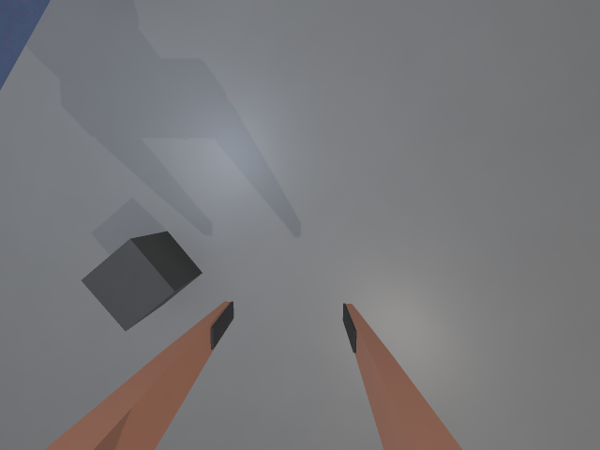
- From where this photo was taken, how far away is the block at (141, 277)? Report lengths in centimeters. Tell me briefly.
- Approximately 18.1 cm.
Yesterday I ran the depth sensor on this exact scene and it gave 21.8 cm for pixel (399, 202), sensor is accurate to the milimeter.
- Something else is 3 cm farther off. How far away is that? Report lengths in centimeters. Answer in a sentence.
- That comes to 24.8 cm.
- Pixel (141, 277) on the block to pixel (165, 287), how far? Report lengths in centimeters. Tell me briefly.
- Straight line: 1.9 cm.
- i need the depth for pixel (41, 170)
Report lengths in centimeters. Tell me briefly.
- Depth: 22.5 cm.
